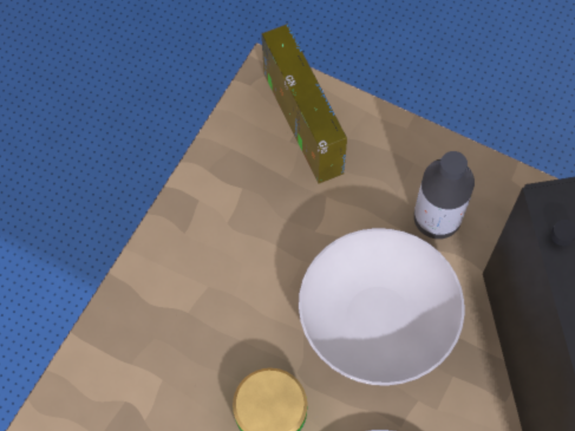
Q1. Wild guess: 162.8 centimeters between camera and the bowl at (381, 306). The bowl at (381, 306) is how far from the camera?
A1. 122.2 centimeters

